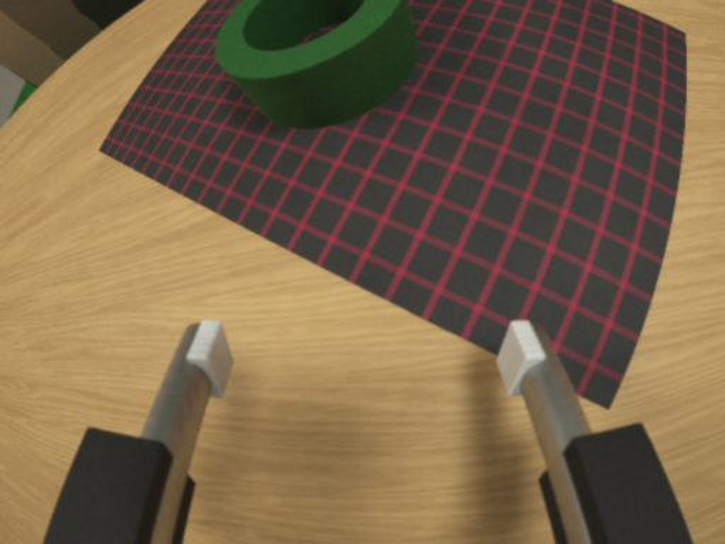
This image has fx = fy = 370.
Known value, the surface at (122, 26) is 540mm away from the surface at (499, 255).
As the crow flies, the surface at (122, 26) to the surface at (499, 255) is 540mm.
